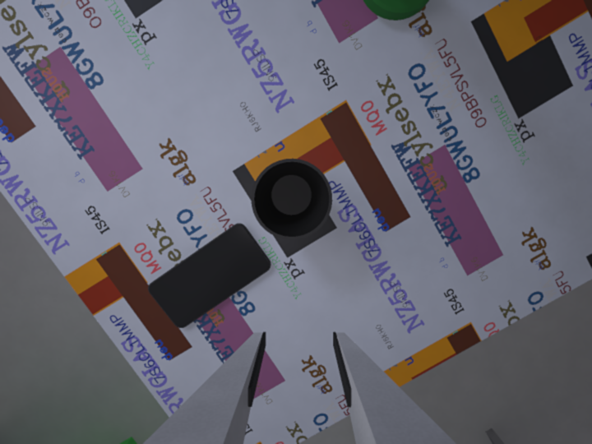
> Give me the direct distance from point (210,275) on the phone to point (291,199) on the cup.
About 14.1 cm.
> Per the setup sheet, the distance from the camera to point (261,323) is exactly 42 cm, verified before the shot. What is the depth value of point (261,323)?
42 cm.
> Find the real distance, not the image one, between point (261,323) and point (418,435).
About 36.8 cm.
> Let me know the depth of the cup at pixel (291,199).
About 39.4 cm.
